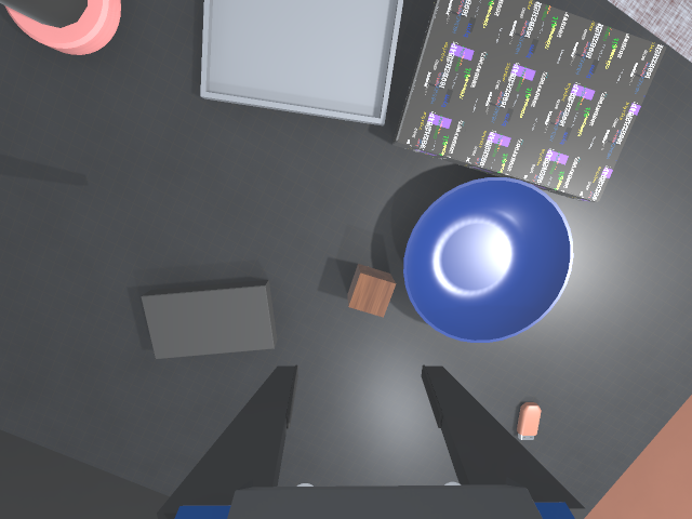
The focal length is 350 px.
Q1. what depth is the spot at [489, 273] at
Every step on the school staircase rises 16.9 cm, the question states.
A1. 37.8 cm.

